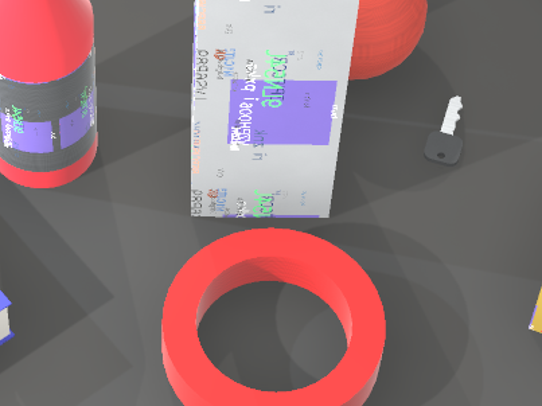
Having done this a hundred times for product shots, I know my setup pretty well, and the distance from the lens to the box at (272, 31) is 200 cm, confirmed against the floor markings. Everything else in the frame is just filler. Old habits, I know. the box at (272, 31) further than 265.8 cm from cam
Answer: no
